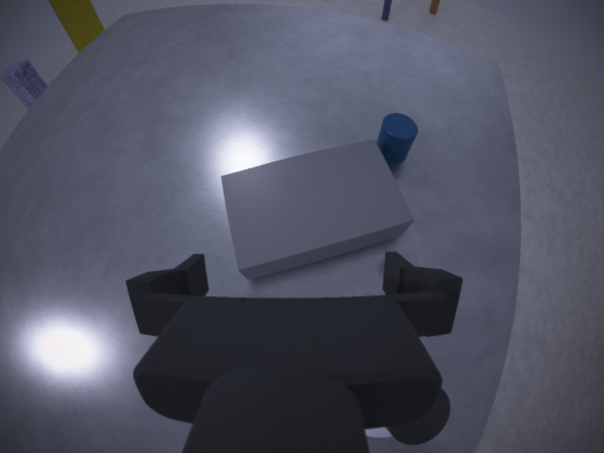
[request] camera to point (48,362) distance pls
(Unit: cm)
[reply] 24
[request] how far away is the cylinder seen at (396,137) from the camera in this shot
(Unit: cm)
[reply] 29
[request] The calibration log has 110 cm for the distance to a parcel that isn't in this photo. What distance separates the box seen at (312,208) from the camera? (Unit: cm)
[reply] 27
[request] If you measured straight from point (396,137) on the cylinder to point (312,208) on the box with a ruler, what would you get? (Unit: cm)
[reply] 13
